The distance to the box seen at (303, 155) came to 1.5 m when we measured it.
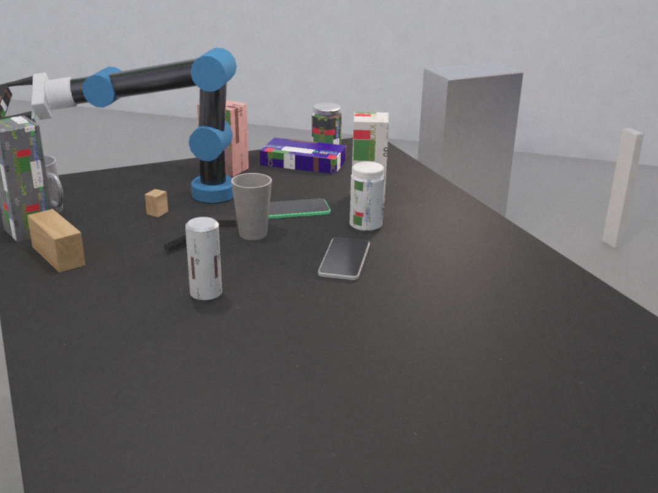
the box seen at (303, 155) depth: 1.5 m
